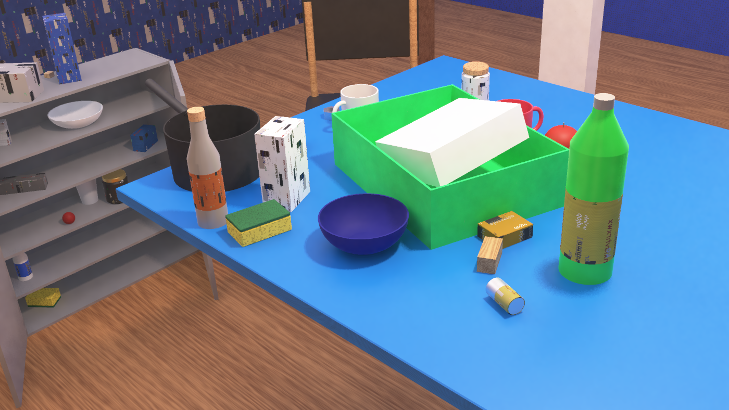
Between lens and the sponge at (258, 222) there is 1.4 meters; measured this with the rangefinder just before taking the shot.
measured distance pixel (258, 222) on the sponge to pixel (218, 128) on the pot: 0.39 meters
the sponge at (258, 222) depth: 1.4 meters
